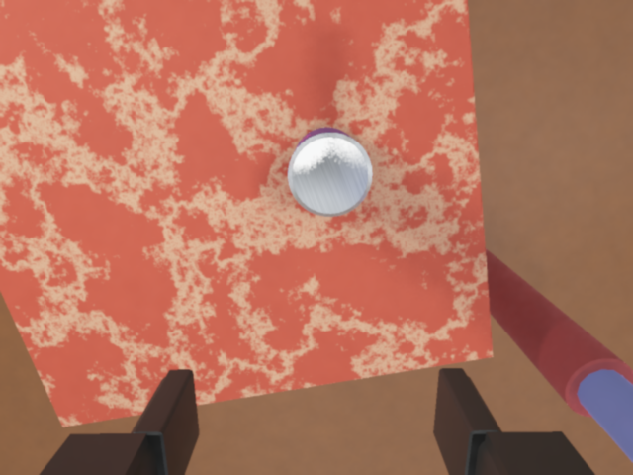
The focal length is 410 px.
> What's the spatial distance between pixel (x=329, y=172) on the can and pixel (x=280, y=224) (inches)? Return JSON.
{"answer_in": 5.7}
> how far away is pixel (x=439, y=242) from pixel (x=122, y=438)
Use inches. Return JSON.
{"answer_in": 17.4}
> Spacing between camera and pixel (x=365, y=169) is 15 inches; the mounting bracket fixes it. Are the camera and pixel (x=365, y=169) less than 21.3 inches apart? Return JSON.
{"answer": true}
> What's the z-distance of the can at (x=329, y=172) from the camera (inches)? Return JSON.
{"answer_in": 15}
